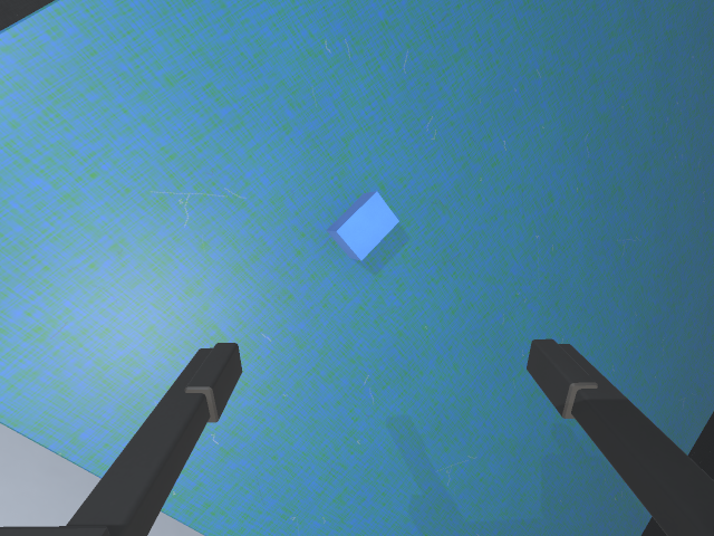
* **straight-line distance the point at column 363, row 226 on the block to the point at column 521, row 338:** 24 centimetres
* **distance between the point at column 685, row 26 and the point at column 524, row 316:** 42 centimetres
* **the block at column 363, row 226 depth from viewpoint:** 25 centimetres
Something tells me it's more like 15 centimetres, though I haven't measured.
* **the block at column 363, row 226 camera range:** 25 centimetres
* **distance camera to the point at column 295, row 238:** 25 centimetres
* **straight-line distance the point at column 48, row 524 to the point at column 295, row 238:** 57 centimetres
